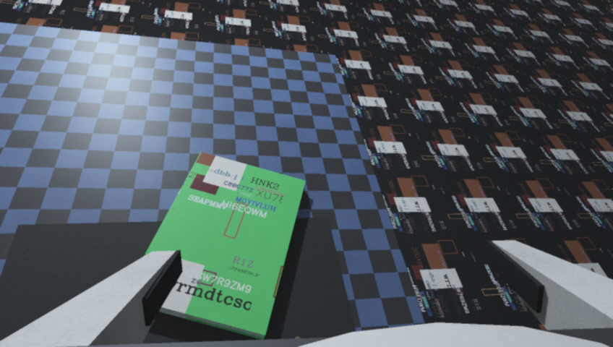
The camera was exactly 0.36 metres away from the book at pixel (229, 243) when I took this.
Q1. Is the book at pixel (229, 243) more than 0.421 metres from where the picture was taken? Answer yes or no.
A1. No

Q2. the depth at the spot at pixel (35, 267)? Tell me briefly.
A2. Depth: 0.323 metres.

